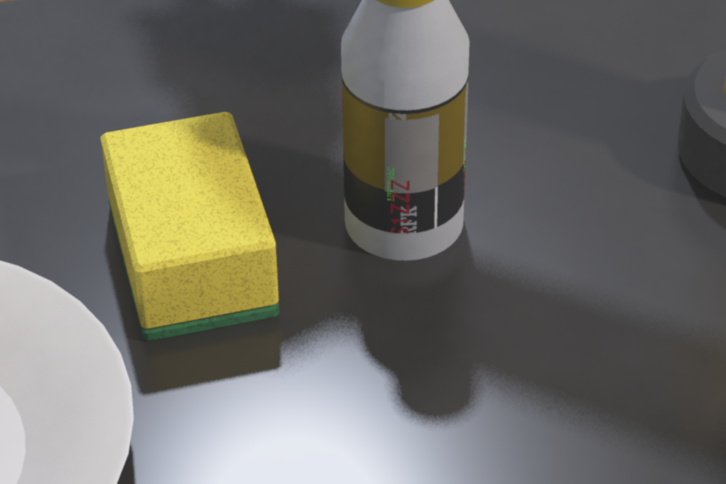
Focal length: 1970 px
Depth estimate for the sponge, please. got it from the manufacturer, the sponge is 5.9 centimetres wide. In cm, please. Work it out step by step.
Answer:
Actual size = 5.9 cm, as given
Opposite edges: (118, 238), (264, 210)
Size in pixels = √((264 − 118)² + (238 − 210)²) = 149 px
Depth = focal length × actual size ÷ size in pixels = 1970 × 5.9 ÷ 149 = 78.0 cm
